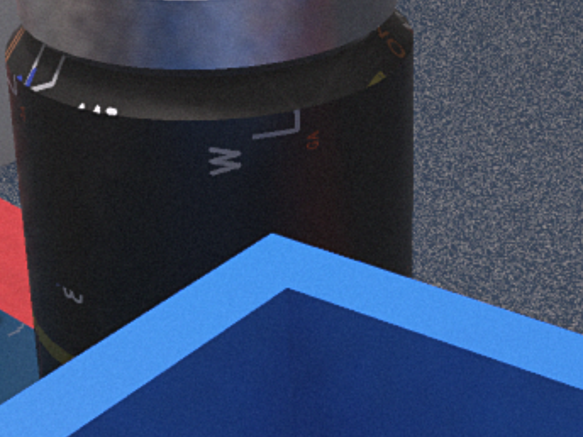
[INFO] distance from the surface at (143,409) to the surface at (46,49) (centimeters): 7.7
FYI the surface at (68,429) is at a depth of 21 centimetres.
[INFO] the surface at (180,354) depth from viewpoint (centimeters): 22.4
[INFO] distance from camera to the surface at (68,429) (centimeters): 21
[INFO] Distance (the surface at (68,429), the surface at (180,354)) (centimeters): 2
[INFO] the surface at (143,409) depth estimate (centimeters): 22
